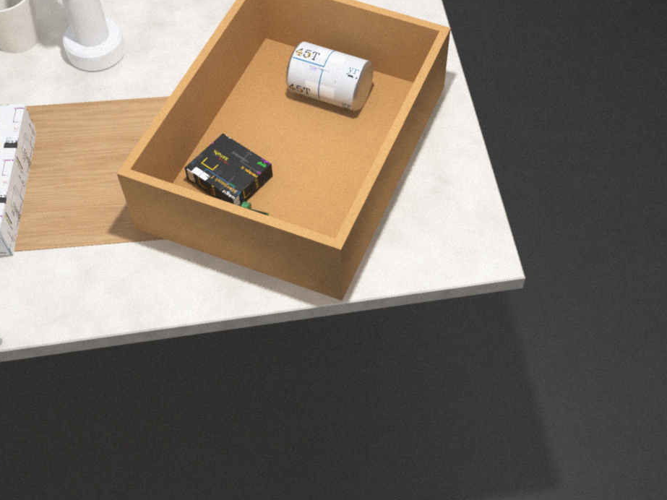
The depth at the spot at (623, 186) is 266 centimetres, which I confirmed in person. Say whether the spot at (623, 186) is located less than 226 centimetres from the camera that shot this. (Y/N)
N
